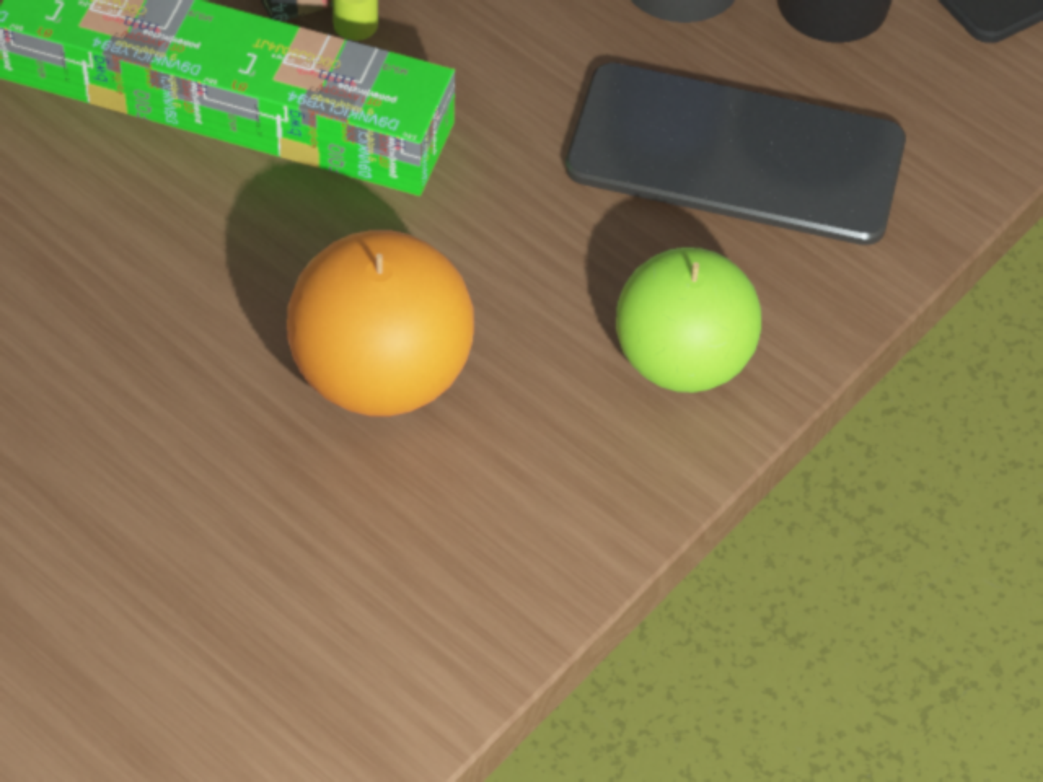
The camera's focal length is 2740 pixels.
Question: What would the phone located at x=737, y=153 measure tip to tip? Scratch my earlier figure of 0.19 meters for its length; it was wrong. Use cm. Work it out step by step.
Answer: Depth ≈ 125.6 cm
Edges: (579, 118), (895, 187)
Size in pixels = √((895 - 579)² + (187 - 118)²) = 323 px
Physical size = depth · size in pixels / focal length = 125.6 · 323 / 2740 = 14.8 cm
